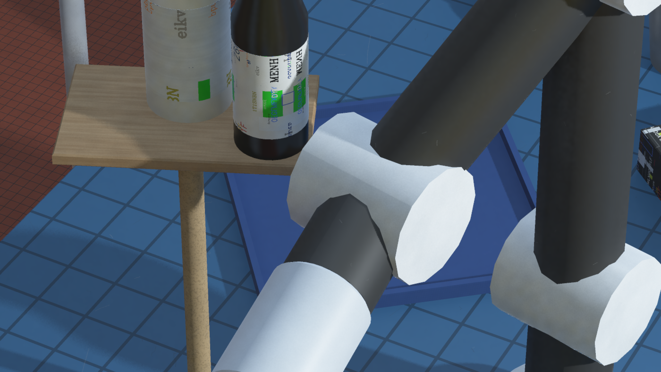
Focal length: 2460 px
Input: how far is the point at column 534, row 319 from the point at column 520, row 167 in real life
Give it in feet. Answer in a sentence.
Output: From the point at column 520, row 167 to the point at column 534, row 319 it is 1 ft.
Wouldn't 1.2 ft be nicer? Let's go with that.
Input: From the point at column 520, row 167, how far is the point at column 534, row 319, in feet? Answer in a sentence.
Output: Measured in 3D, the distance from the point at column 520, row 167 to the point at column 534, row 319 is 1 ft.
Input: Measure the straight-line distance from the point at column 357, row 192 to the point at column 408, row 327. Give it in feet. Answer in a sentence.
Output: The Euclidean distance from the point at column 357, row 192 to the point at column 408, row 327 measures 1.1 ft.
